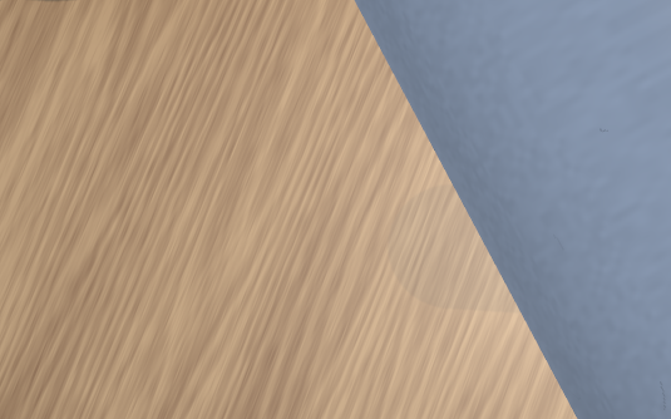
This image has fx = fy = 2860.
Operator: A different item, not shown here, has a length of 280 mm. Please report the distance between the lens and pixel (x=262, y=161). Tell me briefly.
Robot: Somewhere near 838 mm.
